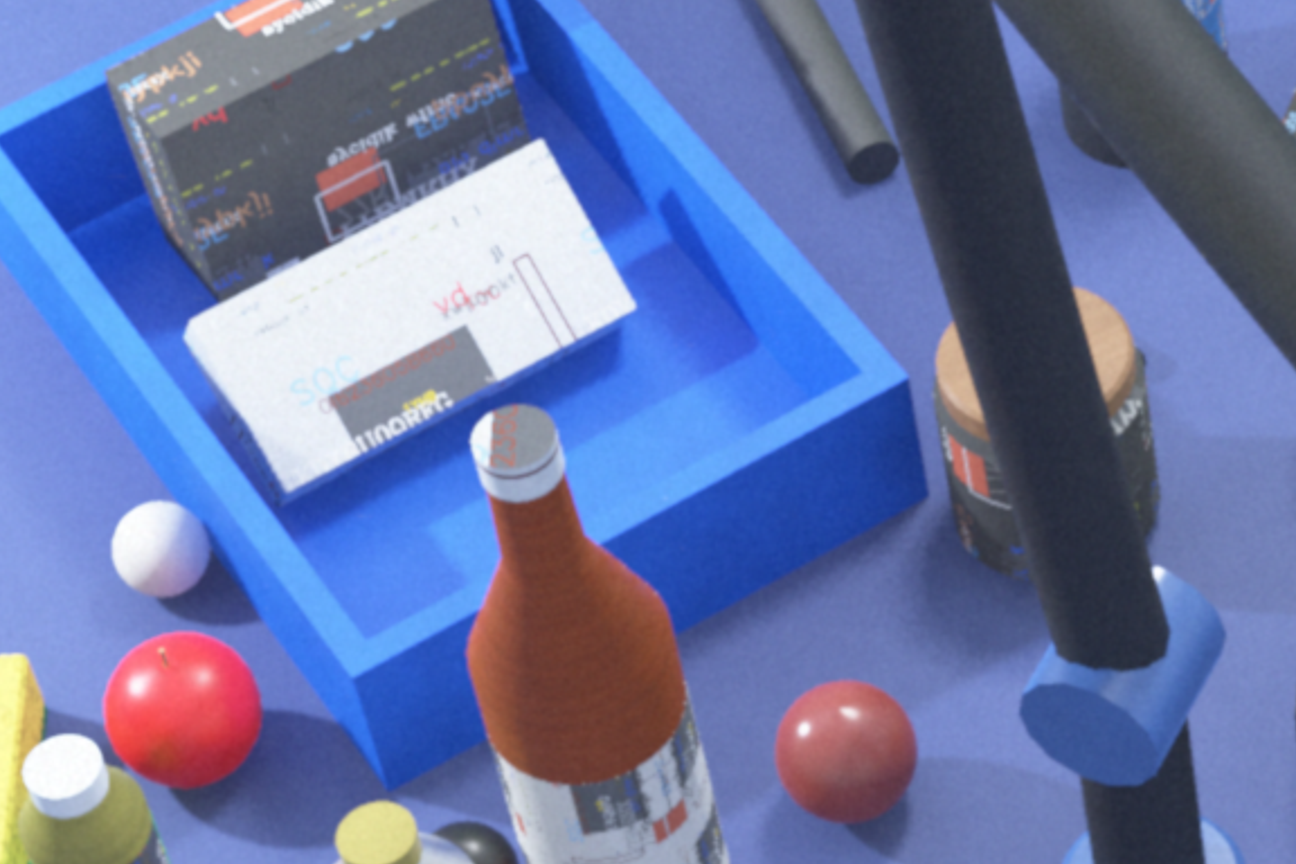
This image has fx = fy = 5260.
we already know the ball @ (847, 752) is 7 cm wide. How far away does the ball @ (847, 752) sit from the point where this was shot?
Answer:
~259 cm
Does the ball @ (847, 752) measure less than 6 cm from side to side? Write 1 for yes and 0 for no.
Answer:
0
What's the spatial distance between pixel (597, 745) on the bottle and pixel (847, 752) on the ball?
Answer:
~21 cm
